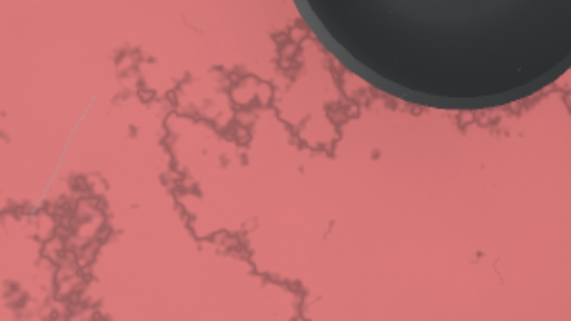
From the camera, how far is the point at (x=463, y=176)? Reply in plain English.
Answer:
It's 24 cm away.
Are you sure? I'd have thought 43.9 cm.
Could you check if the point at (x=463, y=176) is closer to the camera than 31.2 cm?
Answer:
yes
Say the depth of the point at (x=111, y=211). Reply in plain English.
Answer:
Looks like 22.2 cm.
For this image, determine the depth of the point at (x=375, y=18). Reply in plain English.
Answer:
22.8 cm, roughly.
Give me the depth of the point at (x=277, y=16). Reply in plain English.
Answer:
It's roughly 22.8 cm from the lens.
